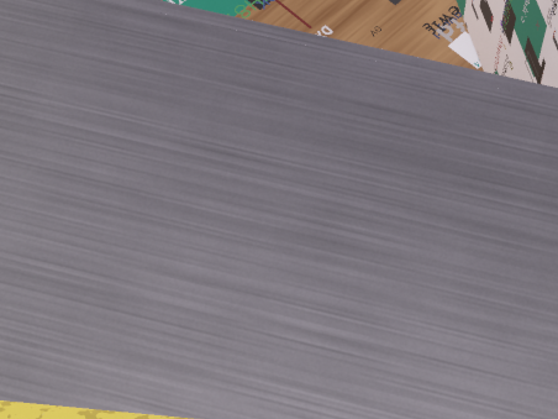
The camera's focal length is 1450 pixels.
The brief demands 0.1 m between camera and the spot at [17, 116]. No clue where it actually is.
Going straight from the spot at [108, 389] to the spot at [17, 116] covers 0.08 m.
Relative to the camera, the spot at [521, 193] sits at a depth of 0.35 m.
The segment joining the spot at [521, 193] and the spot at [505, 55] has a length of 0.38 m.
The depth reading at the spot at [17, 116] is 0.37 m.
